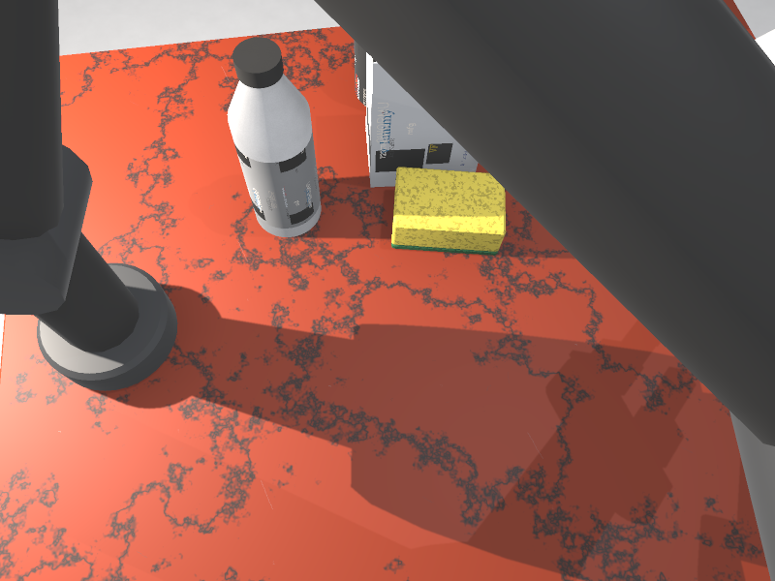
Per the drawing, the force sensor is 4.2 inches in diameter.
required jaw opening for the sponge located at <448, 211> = 3.6 inches
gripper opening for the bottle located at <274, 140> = 2.2 inches
